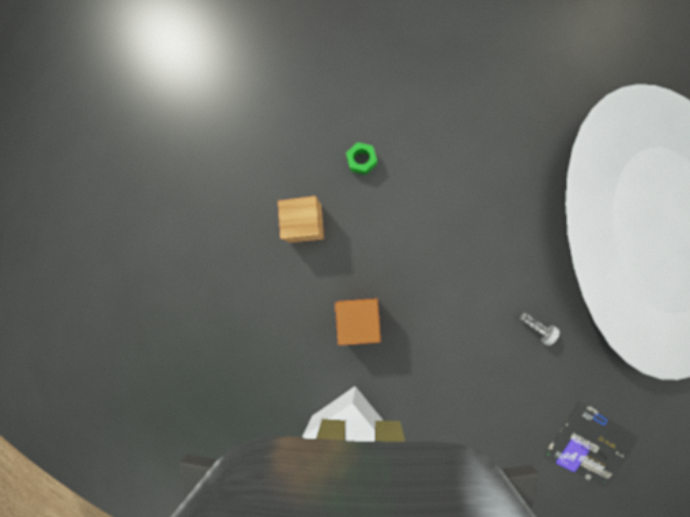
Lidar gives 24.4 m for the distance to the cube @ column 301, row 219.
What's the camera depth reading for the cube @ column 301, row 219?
Roughly 24.4 cm. The 24.4 m figure must have the wrong number or unit.
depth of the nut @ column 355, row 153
26.4 cm.
